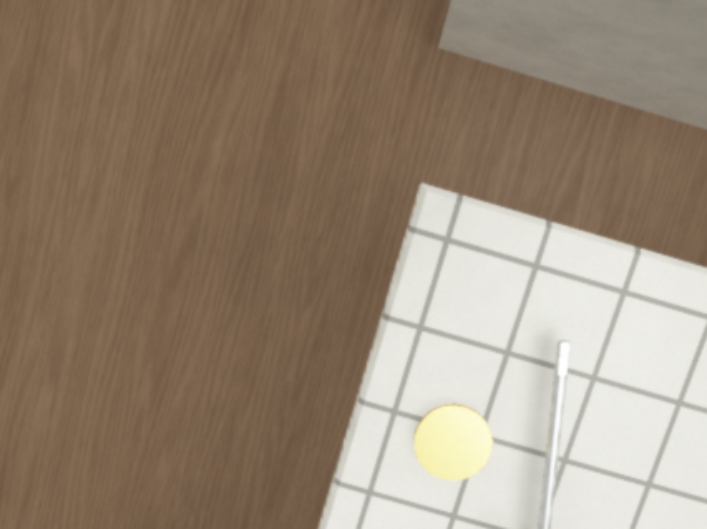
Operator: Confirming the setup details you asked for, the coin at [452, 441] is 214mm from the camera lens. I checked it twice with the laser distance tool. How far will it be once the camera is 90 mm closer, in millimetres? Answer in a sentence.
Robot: That would be 124 mm.
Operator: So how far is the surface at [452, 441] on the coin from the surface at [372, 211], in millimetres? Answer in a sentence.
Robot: The Euclidean distance from the surface at [452, 441] on the coin to the surface at [372, 211] measures 664 mm.
